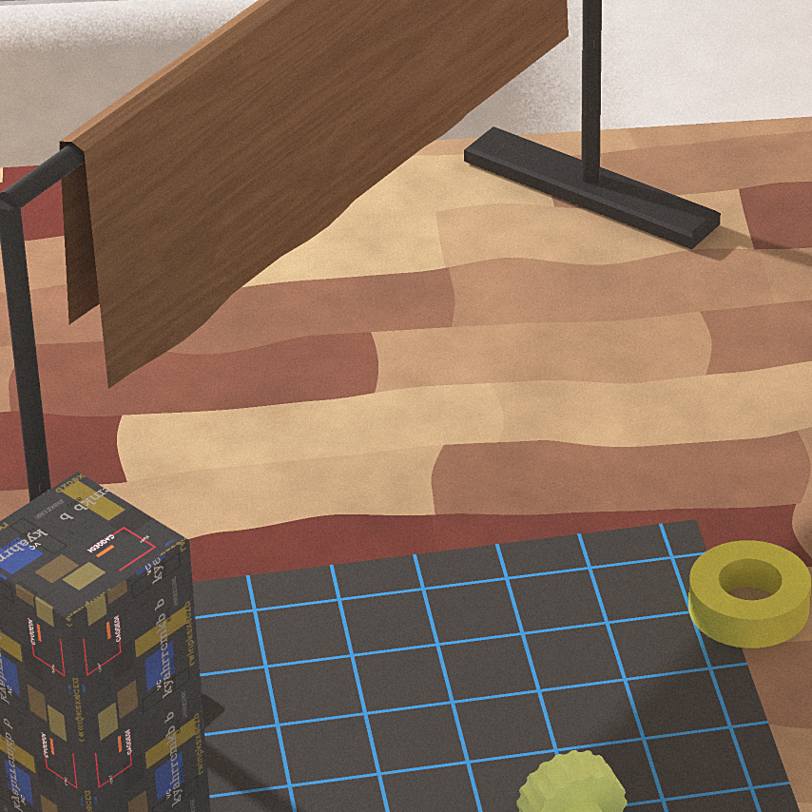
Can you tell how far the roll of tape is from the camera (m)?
~1.79 m.
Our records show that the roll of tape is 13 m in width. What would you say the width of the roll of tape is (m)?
Roughly 0.06 m. The 13 m figure must have the wrong number or unit.
